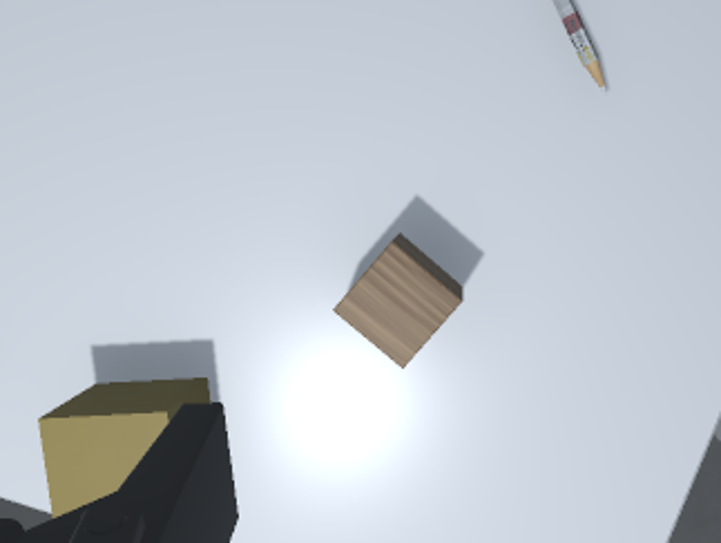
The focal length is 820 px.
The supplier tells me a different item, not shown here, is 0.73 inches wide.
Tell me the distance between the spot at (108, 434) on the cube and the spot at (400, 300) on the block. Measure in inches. 5 inches
